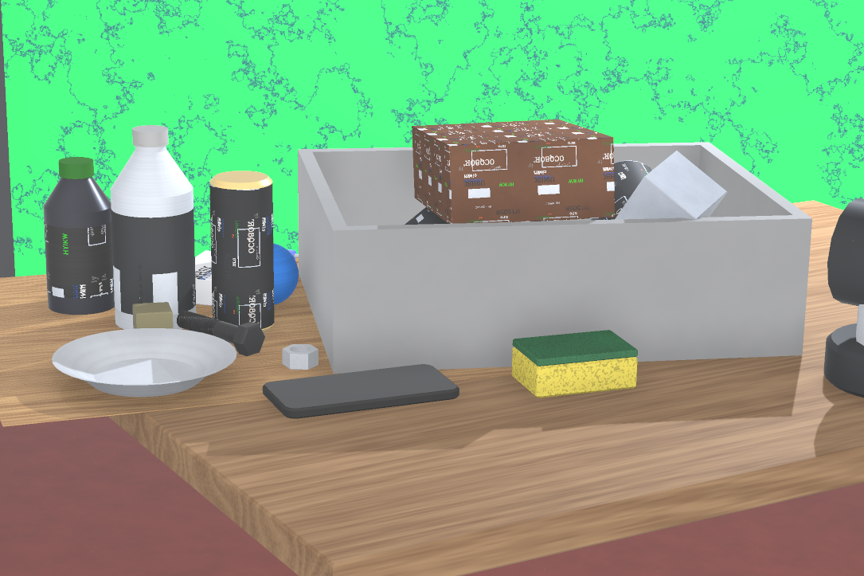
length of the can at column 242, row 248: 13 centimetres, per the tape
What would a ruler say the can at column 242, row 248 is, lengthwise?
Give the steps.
Actual span = 13.0 cm (given)
Answer: 13.0 cm
